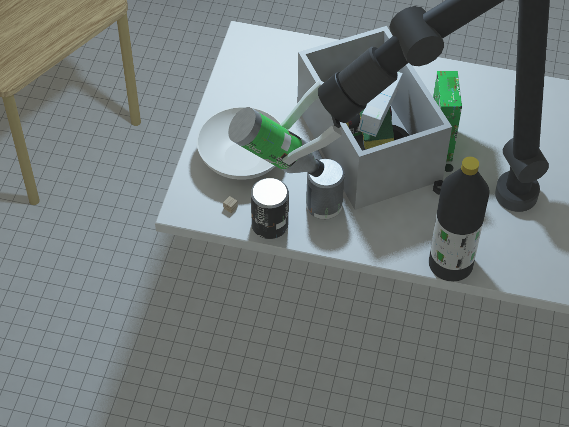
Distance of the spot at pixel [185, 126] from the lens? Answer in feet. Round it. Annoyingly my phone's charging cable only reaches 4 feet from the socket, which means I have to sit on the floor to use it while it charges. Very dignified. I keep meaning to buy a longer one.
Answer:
12
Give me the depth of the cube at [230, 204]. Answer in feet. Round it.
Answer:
8
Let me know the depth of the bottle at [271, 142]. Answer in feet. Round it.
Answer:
7
